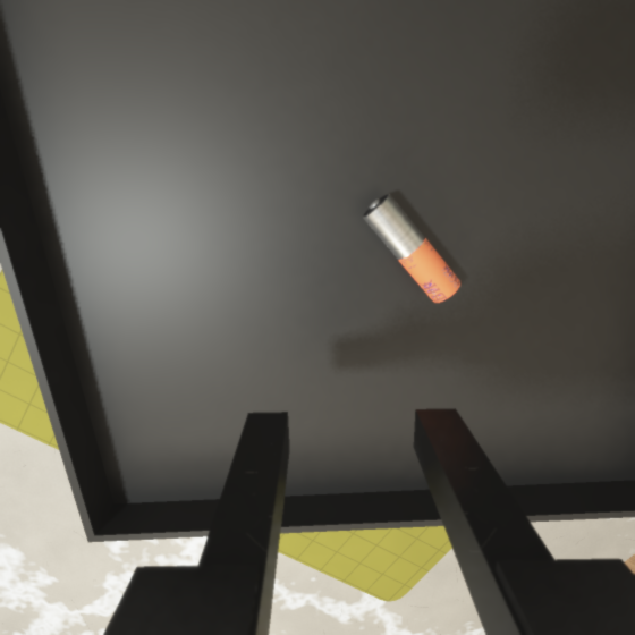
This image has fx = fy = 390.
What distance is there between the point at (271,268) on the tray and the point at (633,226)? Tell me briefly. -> approx 0.161 meters
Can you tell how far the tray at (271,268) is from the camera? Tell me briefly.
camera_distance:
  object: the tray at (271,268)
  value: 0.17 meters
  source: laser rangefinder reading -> From what you told me, 0.17 meters.
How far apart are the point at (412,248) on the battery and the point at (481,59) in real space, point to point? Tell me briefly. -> 0.073 meters
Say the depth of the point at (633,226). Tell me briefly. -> 0.166 meters.
